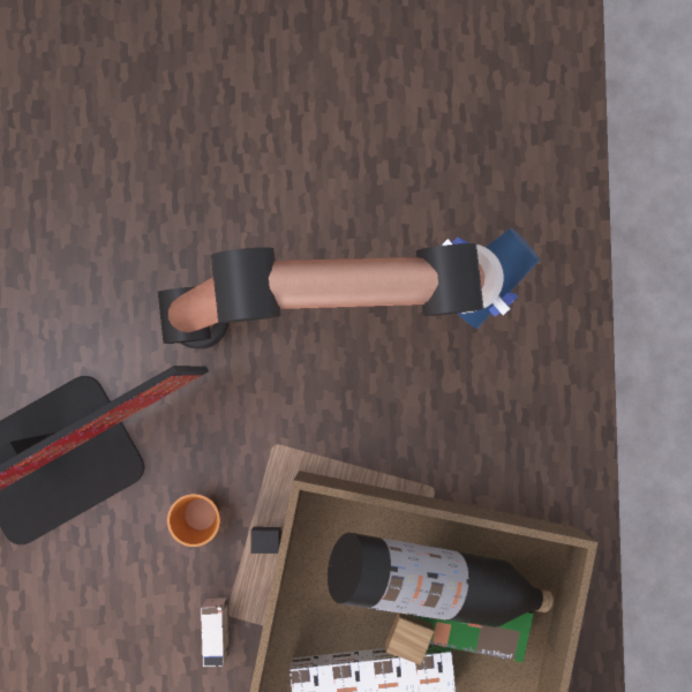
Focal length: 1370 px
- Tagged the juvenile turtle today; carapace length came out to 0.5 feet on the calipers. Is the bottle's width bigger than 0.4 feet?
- no
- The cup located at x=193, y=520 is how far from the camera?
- 6.3 feet
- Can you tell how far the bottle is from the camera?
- 5.6 feet
